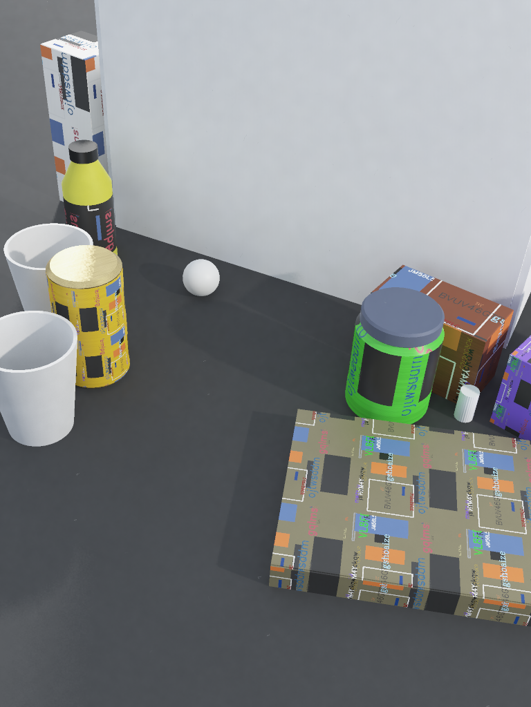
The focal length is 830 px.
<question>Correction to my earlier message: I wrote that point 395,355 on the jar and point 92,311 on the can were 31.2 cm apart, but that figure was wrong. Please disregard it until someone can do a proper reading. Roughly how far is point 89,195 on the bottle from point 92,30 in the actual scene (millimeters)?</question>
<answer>approx 809 mm</answer>
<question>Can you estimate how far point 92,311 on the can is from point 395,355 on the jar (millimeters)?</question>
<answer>About 263 mm, straight-line.</answer>
